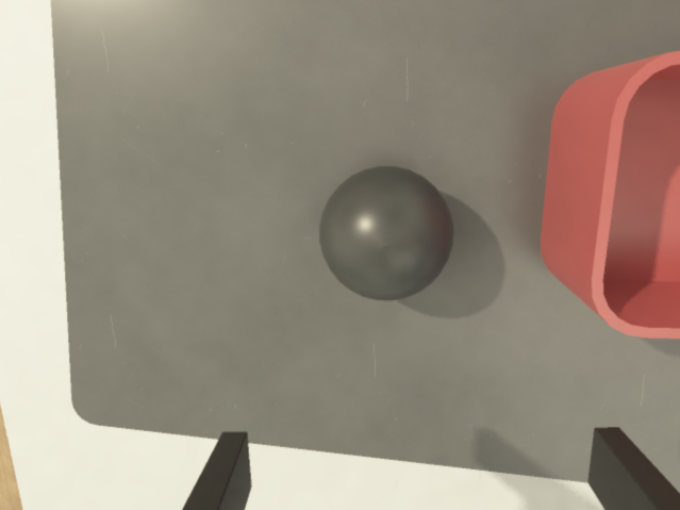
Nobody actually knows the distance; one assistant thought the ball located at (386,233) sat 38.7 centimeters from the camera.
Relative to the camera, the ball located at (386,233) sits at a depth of 21.6 centimeters.
